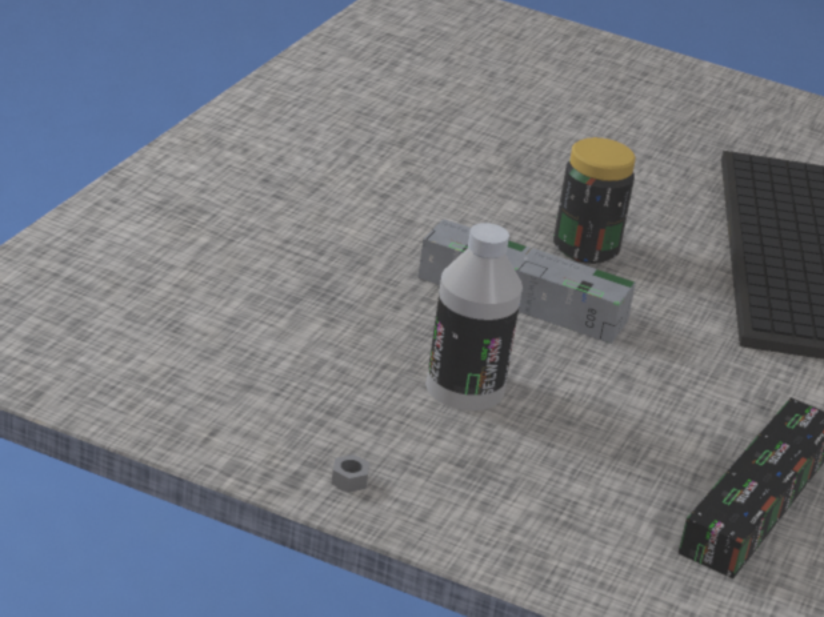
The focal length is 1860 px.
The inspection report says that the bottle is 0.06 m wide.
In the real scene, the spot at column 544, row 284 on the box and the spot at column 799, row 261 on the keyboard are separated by 0.27 m, point to point.
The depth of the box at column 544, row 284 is 1.54 m.
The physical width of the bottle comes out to 0.06 m.
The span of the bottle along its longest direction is 0.15 m.
